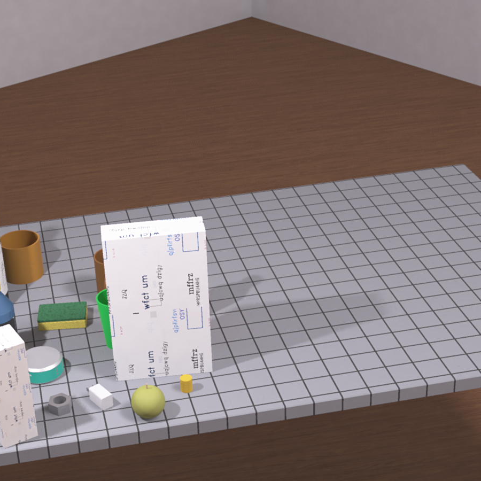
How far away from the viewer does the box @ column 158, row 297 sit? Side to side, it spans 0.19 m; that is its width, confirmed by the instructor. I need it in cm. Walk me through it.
Real size = 19.0 cm (as stated)
Edge pixels: (108, 303), (207, 293)
Size in the image = √((207 - 108)² + (303 - 293)²) = 100 px
Focal length ≈ 1080 px
Depth = focal length · real size / size in the image = 1080 · 19.0 / 100 = 205.2 cm
